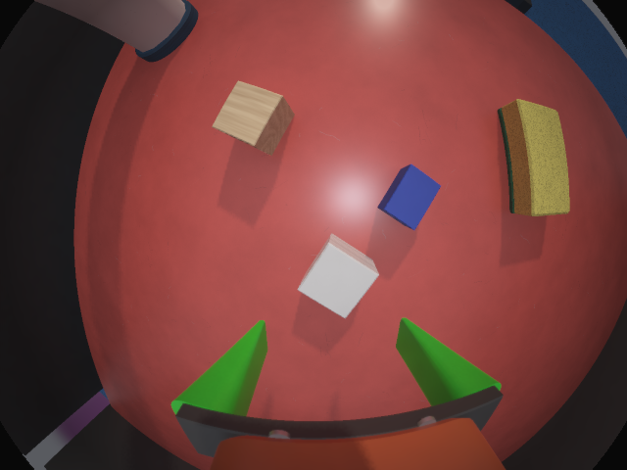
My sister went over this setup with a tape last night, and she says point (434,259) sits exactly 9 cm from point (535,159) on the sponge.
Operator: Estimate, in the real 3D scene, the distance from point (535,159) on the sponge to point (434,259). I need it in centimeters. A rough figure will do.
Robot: Straight line: 9 cm.
